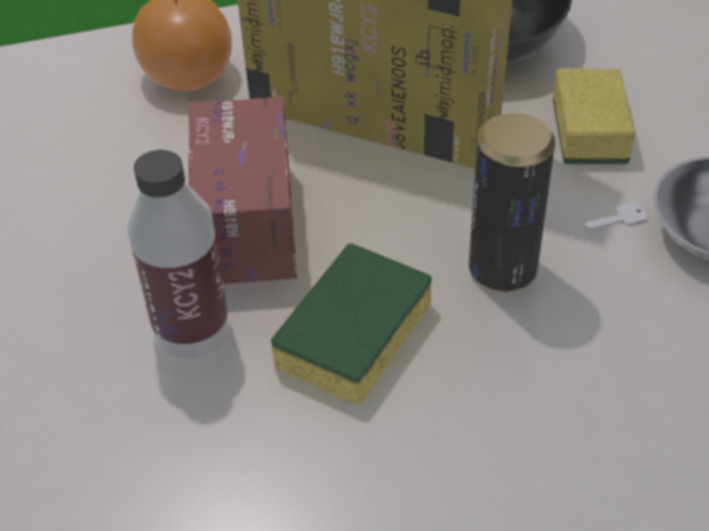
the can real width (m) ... 0.052
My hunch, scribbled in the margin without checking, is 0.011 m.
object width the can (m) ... 0.052
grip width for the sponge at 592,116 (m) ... 0.062
